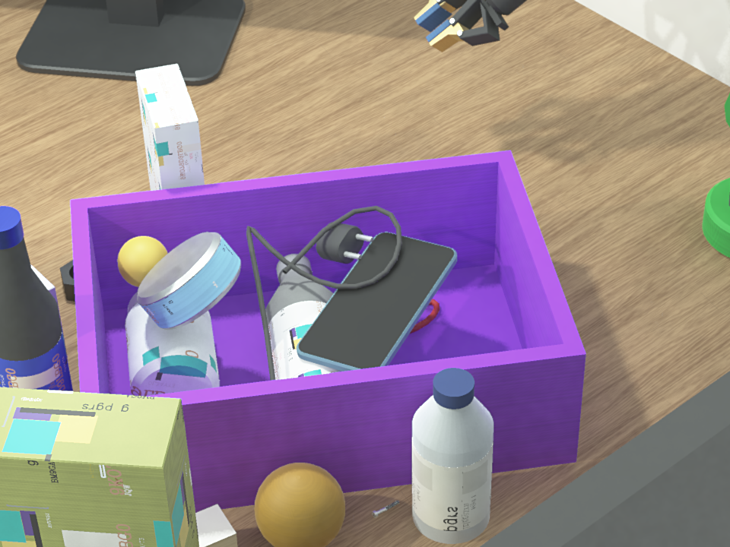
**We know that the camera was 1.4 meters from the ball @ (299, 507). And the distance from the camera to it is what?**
1.4 meters

